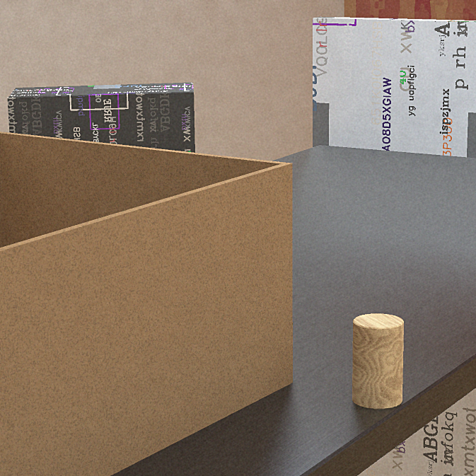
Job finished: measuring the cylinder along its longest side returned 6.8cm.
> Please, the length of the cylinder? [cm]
6.8 centimetres
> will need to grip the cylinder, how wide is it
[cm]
3.5 centimetres
